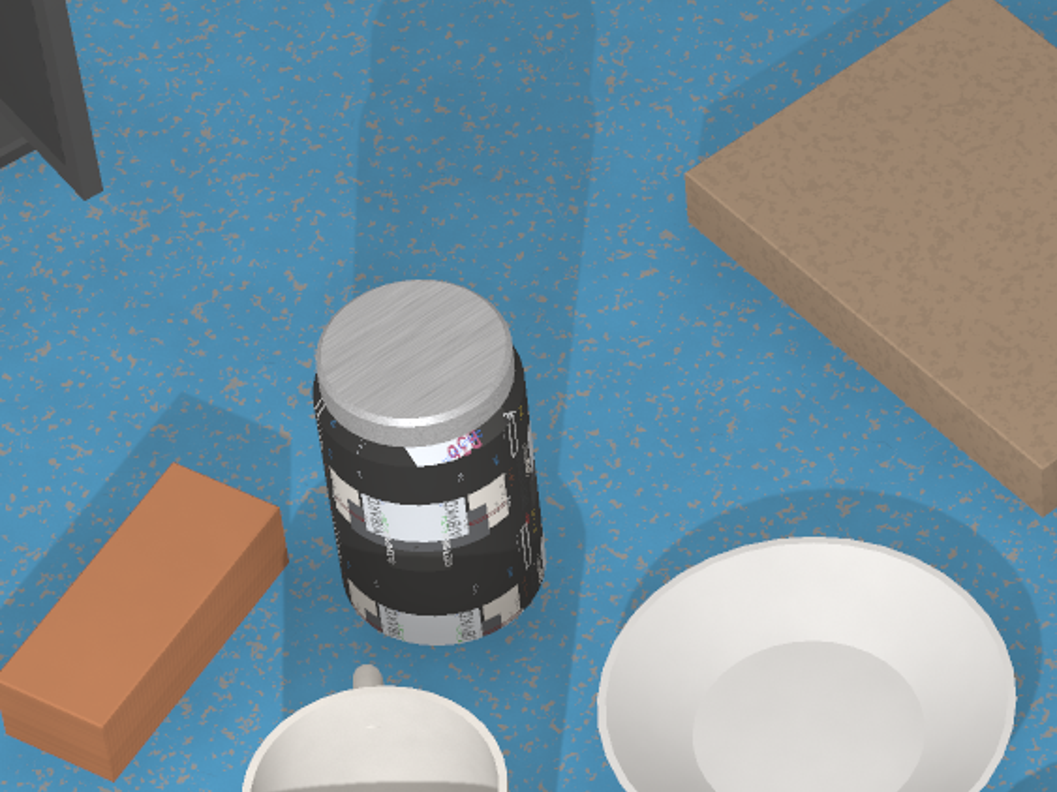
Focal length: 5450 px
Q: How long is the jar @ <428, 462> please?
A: Around 0.14 m long.
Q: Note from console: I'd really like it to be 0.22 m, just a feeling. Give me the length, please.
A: About 0.14 m, I think.
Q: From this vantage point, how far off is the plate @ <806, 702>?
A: 1.97 m, roughly.
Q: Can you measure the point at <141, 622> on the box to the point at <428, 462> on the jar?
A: About 0.13 m.
